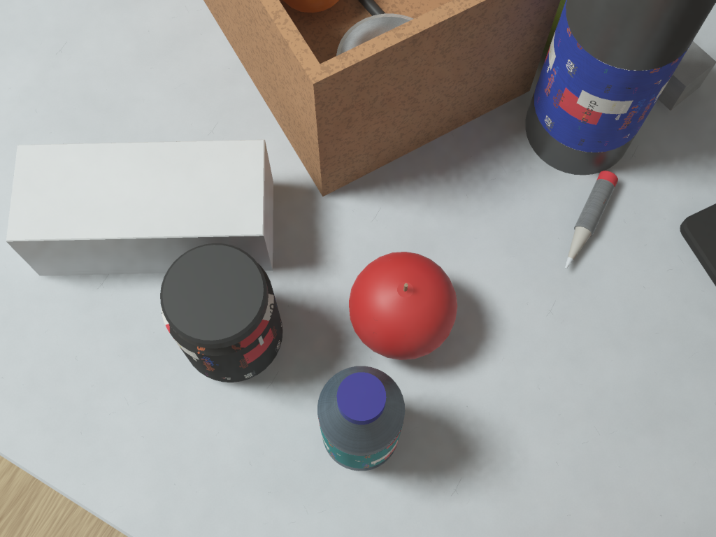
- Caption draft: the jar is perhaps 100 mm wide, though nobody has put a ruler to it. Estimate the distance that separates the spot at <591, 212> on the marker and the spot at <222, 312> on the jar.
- Approximately 307 mm.
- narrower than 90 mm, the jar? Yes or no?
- Yes.
